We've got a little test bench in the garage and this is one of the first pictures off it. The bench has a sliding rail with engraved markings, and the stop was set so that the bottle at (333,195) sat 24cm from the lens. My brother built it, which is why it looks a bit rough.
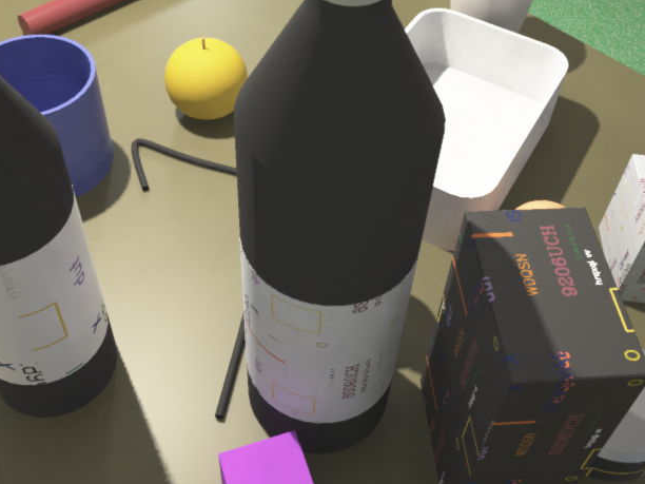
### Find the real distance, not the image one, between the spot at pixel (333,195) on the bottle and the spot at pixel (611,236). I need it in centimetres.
It comes to 26.3 centimetres.

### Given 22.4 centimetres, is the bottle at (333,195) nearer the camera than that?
No.

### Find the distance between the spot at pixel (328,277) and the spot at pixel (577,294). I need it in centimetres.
Straight line: 8.8 centimetres.

